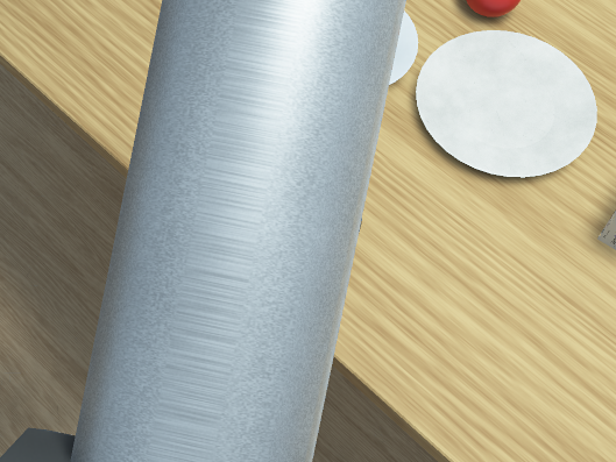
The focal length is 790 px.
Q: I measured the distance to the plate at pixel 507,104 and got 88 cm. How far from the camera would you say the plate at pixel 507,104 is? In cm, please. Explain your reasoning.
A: Distance ≈ 88.0 cm, as given
Answer: 88.0 cm
